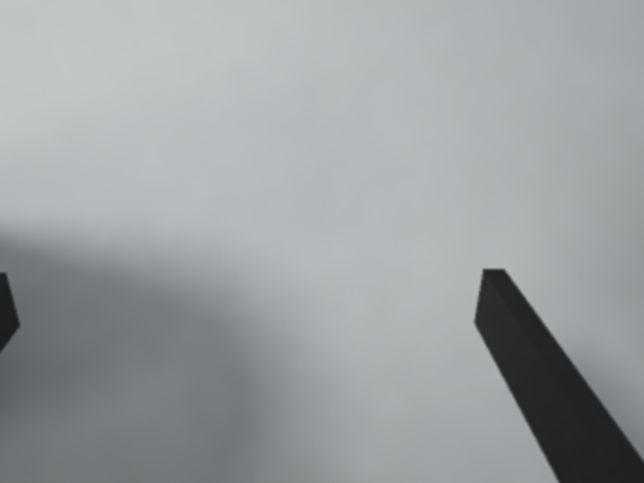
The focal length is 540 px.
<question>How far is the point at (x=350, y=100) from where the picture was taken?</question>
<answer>It's 7.7 in away.</answer>
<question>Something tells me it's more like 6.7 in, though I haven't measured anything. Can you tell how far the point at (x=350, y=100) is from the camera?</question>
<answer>The camera is 7.7 in from the point at (x=350, y=100).</answer>
